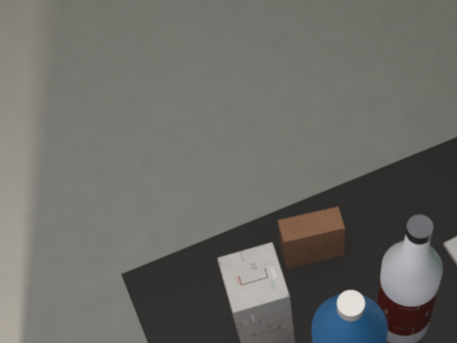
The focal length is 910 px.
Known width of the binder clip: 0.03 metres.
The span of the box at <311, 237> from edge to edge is 0.09 metres.
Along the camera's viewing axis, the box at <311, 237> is 1.26 metres out.
